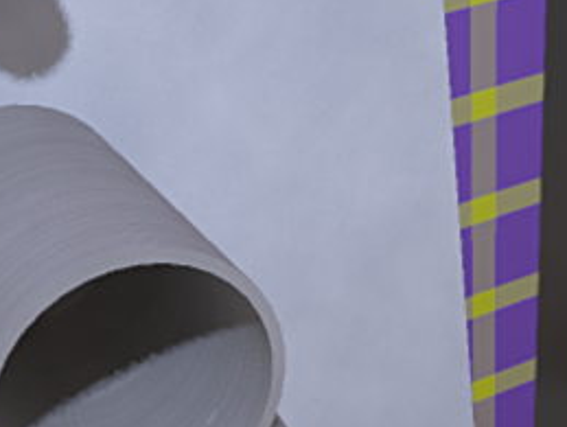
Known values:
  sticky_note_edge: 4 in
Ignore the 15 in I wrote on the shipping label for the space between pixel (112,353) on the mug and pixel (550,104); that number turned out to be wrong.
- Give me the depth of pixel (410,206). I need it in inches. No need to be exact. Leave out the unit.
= 14
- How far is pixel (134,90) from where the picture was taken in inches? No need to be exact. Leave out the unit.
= 12
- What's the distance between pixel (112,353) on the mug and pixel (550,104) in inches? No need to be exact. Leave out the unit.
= 51
